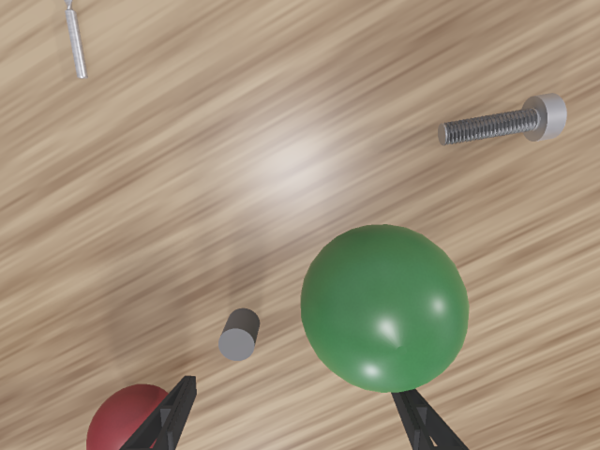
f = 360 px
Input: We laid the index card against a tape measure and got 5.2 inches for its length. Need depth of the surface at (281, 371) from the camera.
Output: 7.7 inches
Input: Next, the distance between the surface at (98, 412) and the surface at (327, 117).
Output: 6.9 inches
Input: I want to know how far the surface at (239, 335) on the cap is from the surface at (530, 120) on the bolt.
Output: 6.2 inches
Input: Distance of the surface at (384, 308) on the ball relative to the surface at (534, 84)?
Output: 4.9 inches
